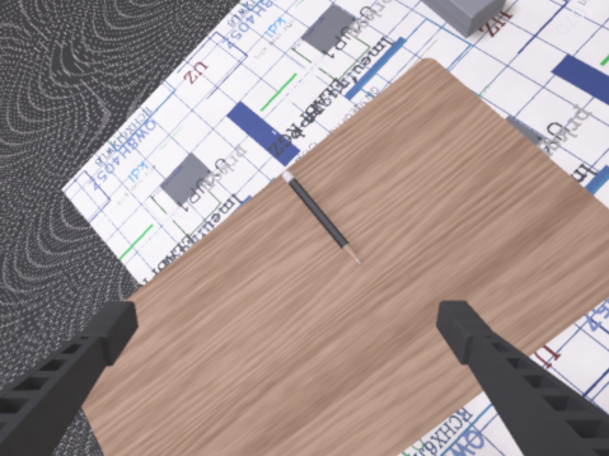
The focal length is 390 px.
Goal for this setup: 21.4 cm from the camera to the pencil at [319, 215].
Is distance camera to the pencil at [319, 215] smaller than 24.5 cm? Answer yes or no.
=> No.
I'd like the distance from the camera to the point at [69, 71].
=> 132.9 cm.
